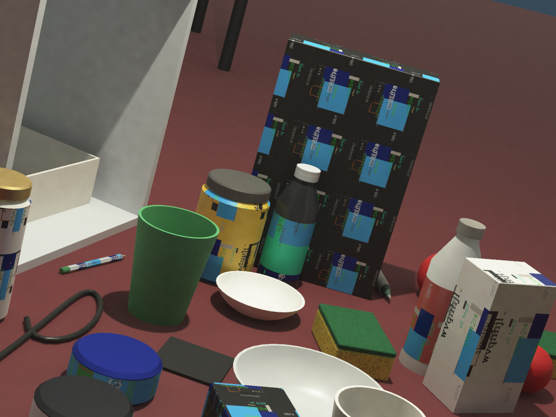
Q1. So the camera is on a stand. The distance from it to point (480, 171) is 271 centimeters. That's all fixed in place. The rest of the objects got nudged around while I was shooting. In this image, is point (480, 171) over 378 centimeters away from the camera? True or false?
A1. False

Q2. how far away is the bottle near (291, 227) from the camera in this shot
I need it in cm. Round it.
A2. 163 centimeters

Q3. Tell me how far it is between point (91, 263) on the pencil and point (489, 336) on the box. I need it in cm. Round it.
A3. 54 centimeters

